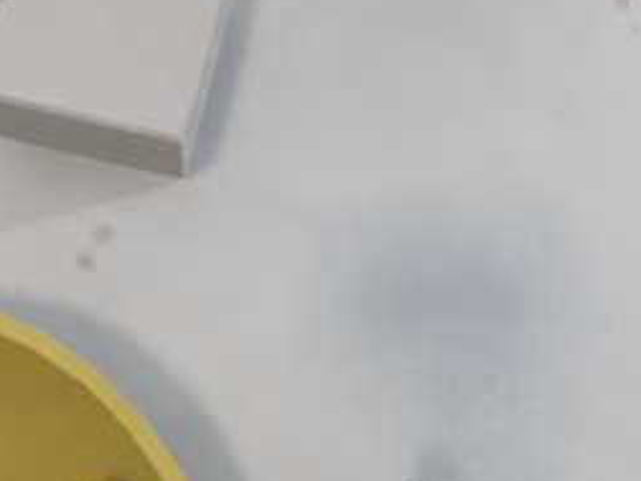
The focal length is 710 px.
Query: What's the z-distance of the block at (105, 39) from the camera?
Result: 13 centimeters
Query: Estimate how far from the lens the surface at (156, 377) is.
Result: 14 centimeters
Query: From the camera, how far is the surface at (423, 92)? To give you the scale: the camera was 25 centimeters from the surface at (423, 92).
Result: 25 centimeters
